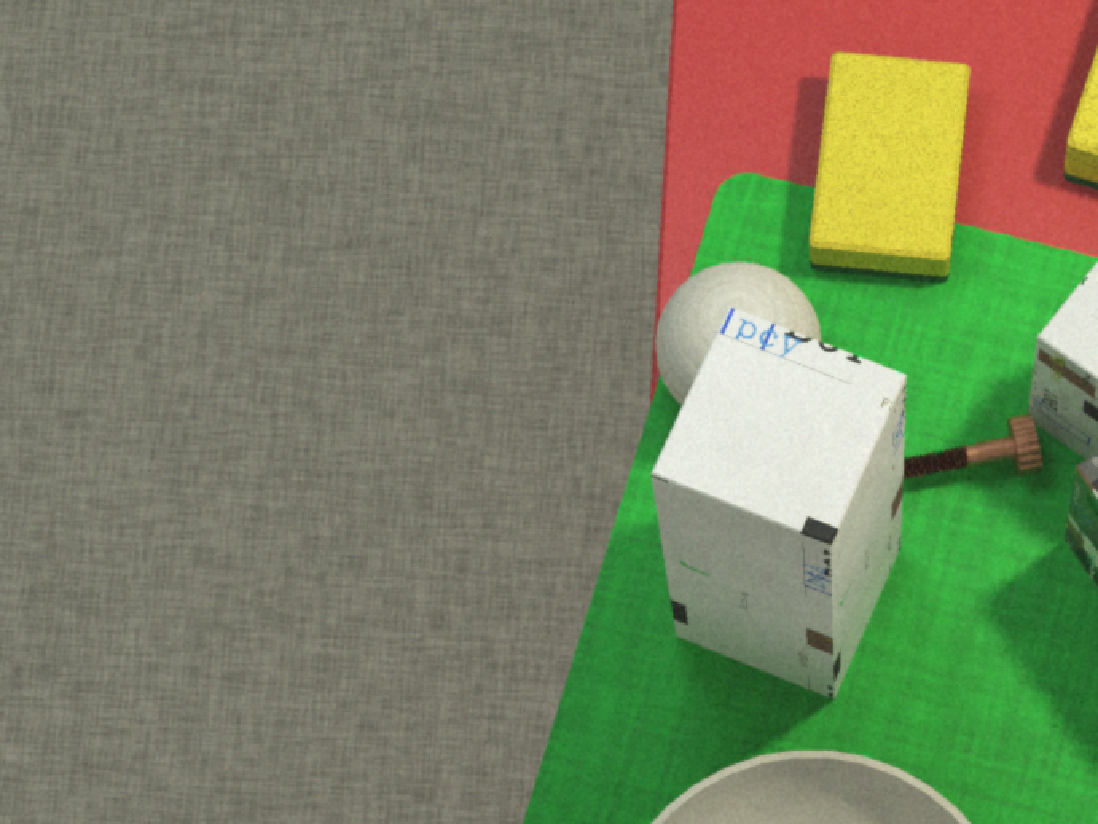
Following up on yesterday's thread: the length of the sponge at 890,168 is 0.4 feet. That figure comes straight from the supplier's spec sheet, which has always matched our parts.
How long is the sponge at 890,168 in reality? It's 0.4 feet long.
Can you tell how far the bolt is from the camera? Depth: 6.5 feet.
